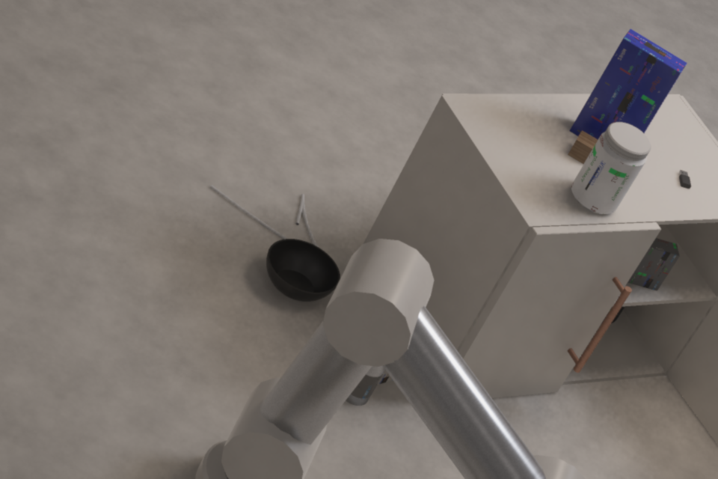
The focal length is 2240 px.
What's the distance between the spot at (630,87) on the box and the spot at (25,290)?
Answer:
2.9 feet
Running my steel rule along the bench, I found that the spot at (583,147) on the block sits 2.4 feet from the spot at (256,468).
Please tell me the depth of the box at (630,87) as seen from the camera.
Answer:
10.8 feet
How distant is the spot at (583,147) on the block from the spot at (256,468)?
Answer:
2.4 feet
